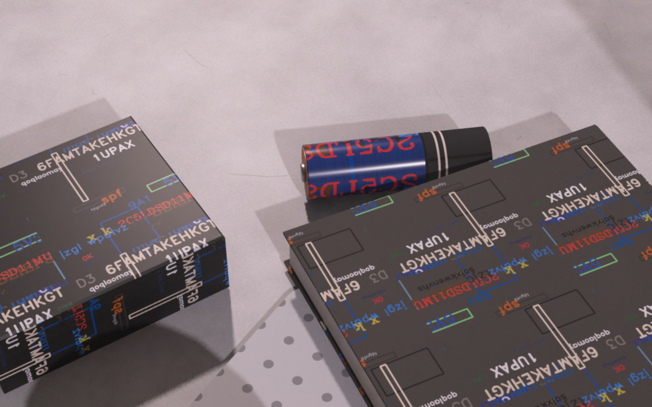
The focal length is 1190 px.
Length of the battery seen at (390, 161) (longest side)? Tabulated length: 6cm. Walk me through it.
True size = 6.0 cm (as stated)
Answer: 6.0 cm
